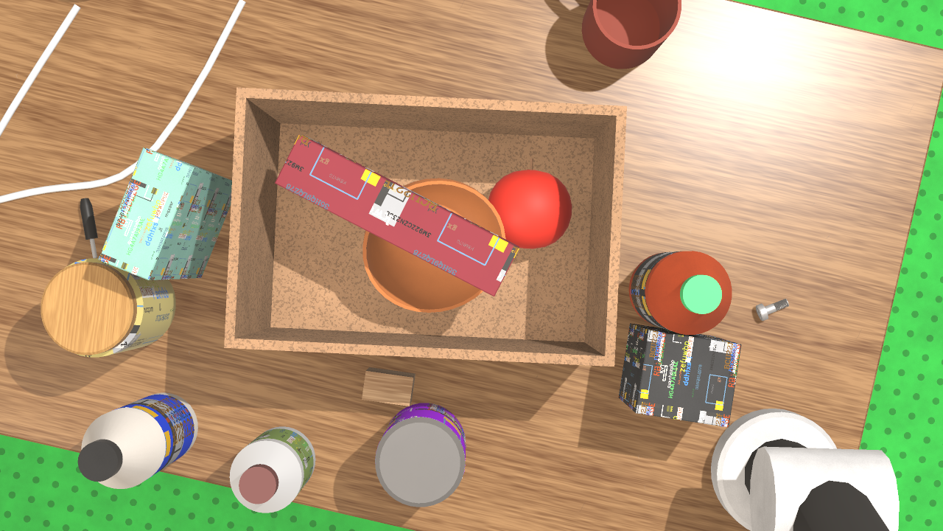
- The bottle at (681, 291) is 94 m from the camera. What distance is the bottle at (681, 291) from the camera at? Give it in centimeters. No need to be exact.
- I think there's been a mix-up: it looks like 94 centimeters, not 94 m.
